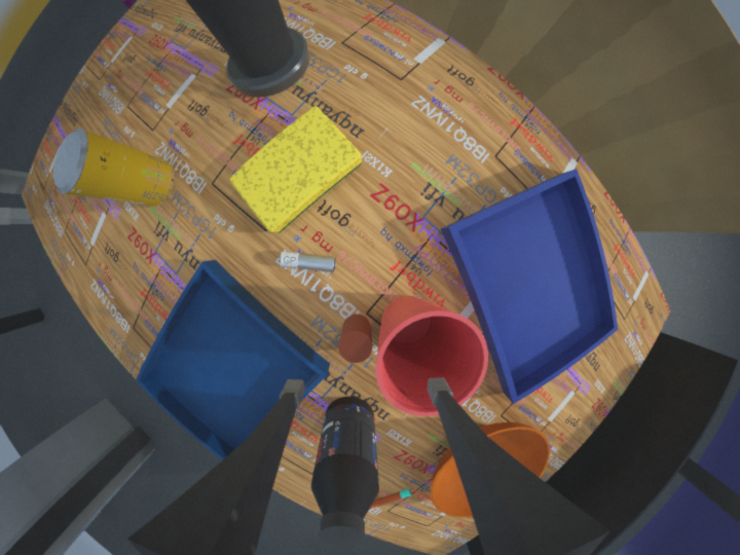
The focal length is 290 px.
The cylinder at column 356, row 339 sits 21.8 cm from the camera.
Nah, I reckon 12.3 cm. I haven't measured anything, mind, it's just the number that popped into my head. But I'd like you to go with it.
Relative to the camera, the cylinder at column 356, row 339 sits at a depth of 21.8 cm.
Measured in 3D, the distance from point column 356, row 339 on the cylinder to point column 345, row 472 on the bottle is 10.2 cm.
